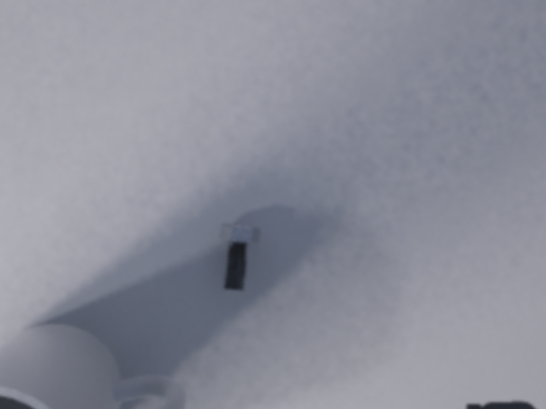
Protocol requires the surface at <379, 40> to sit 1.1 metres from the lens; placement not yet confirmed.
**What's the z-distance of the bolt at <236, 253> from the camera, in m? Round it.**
0.28

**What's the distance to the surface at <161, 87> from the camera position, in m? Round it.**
0.29

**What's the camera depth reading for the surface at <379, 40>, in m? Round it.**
0.31

